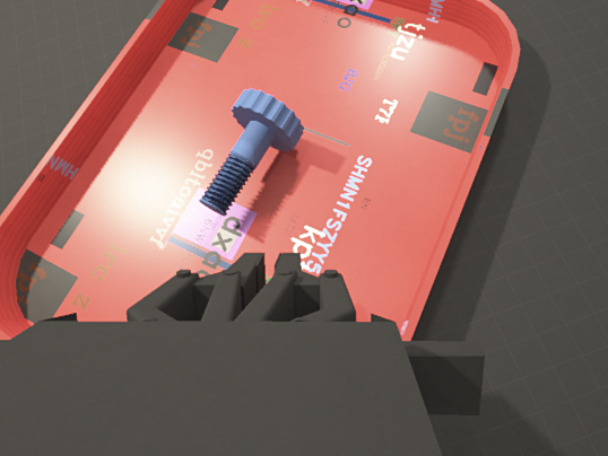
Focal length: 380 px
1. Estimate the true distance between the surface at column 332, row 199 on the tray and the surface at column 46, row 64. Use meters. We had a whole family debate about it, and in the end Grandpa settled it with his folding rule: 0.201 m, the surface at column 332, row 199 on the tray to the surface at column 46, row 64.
0.201 m
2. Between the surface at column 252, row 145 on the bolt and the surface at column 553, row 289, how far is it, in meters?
0.15 m
